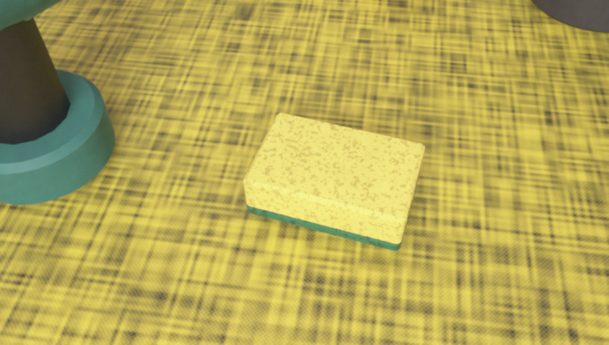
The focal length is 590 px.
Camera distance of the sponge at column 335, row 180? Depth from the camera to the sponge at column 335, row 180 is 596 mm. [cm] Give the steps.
Distance ≈ 59.6 cm (as stated)
Answer: 59.6 cm
